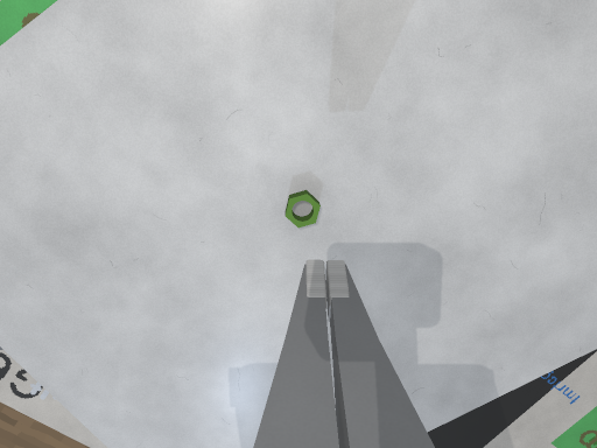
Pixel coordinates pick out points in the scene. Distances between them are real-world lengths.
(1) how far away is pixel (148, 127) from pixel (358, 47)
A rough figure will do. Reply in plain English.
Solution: A straight line from pixel (358, 47) to pixel (148, 127) would be 11 cm long.
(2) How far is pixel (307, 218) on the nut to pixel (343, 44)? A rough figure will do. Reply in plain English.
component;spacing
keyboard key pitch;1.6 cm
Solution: In the real scene, pixel (307, 218) on the nut and pixel (343, 44) are separated by 8 cm, point to point.
